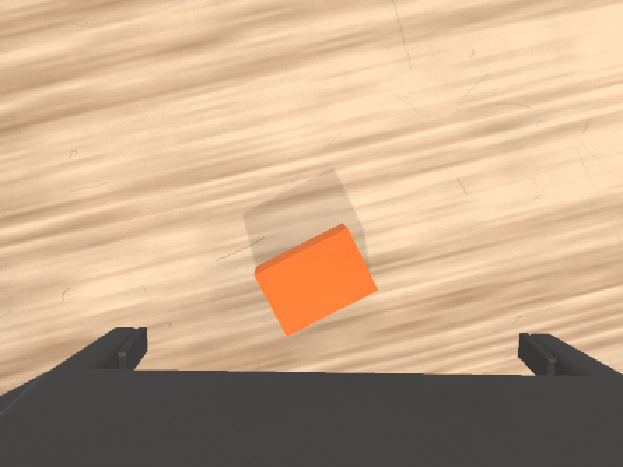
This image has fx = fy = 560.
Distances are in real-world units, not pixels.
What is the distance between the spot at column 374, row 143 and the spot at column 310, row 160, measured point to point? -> 31mm
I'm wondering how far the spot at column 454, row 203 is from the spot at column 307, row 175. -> I get 72mm.
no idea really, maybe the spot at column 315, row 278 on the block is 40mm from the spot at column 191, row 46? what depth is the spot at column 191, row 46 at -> I'd estimate 248mm.
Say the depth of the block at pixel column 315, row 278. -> About 246mm.
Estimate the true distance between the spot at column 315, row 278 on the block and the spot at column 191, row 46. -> Roughly 118mm in a straight line.
